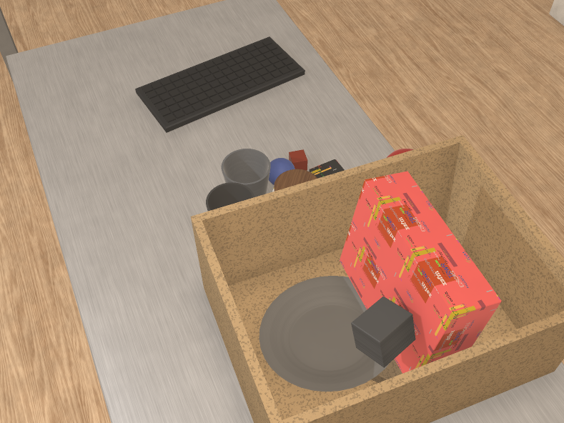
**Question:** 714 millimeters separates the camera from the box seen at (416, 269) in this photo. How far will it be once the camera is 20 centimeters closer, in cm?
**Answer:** 51.4

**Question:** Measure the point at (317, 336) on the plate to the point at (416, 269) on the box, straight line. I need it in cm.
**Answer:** 21.2

